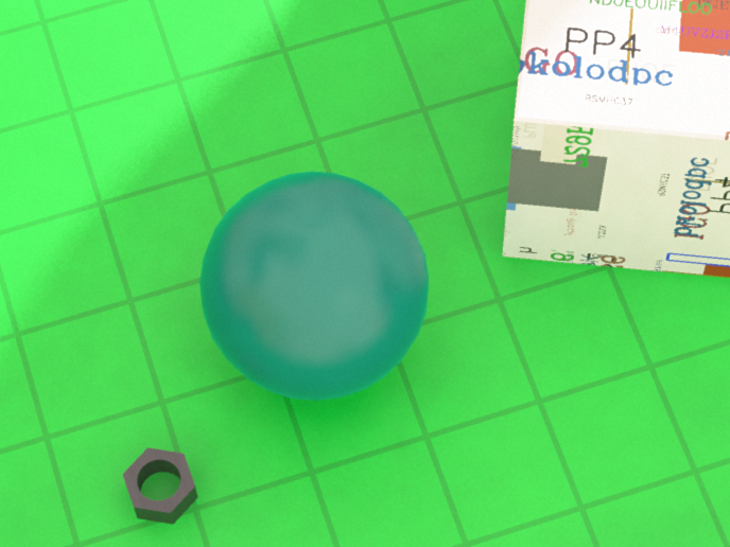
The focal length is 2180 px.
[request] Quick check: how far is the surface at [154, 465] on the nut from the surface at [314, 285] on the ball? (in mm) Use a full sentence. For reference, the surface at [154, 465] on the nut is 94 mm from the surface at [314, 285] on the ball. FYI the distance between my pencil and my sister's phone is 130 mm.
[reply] A straight line from the surface at [154, 465] on the nut to the surface at [314, 285] on the ball would be 94 millimeters long.
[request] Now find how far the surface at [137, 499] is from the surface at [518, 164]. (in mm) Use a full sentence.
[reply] The 3D distance between the surface at [518, 164] and the surface at [137, 499] comes to 169 millimeters.
